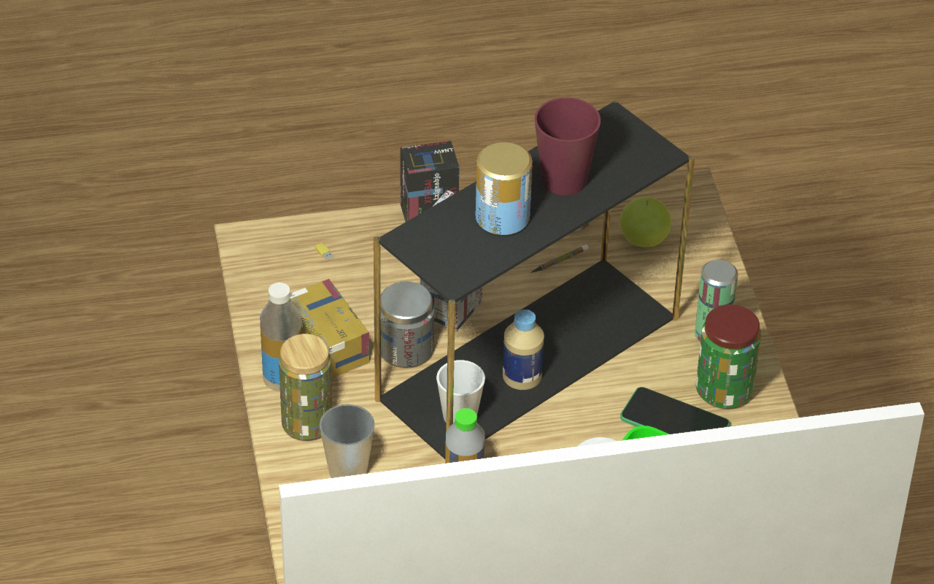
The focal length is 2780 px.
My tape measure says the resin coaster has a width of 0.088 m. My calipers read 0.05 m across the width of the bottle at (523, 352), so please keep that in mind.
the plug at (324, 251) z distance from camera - 3.81 m.
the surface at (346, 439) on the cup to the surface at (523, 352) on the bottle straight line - 0.26 m.
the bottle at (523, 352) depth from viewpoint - 3.59 m.
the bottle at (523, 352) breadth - 0.05 m.
